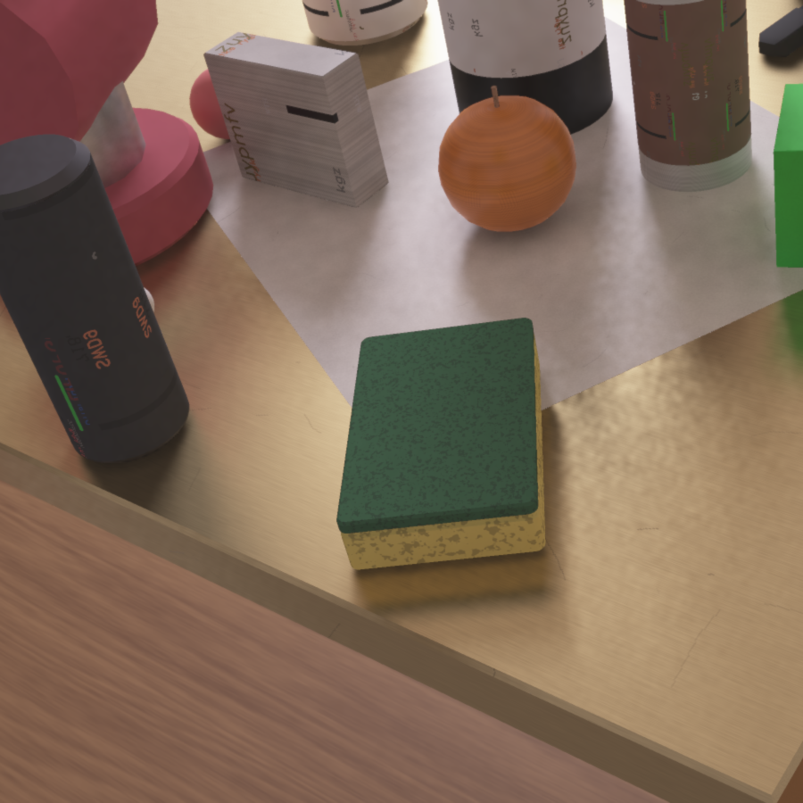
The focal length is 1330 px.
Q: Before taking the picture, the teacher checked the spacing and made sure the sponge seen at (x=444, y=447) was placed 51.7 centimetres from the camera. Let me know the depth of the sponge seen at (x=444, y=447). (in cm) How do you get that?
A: Depth = 51.7 cm (given)
No estimate is needed, so the answer is 51.7 cm.
